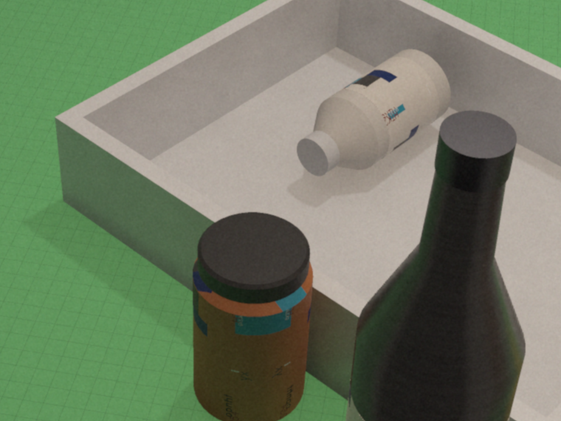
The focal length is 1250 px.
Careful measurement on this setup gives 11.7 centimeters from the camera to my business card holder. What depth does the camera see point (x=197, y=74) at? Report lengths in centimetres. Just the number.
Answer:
92.7
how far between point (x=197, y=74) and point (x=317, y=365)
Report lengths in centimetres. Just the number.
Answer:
26.2
